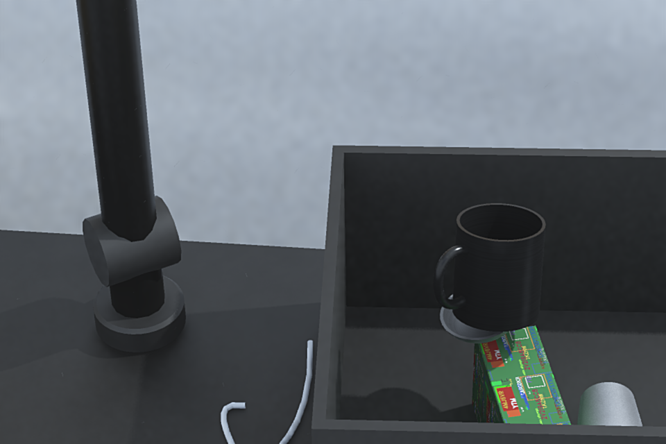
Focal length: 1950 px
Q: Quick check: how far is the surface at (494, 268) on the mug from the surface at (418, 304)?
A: 0.28 meters or so.
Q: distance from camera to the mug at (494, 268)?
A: Maybe 1.87 meters.
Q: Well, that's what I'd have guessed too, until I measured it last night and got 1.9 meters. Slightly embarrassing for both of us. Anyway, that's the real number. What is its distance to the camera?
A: 1.9 meters from the camera.
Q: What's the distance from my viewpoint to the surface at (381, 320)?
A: It's 2.17 meters away.
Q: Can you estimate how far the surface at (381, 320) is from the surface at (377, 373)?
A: I get 0.08 meters.
